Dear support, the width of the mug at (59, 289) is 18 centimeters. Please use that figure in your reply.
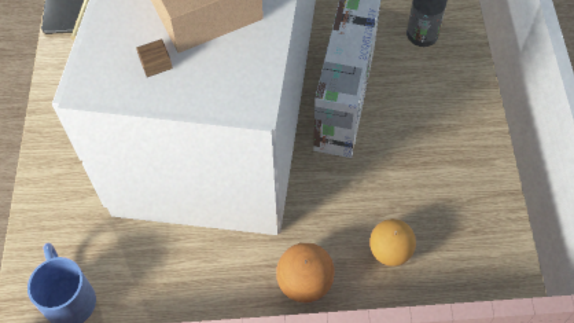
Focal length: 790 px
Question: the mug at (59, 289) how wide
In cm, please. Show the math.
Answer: Real span = 18.0 cm (given)
There's nothing to calculate: the width is 18.0 cm.
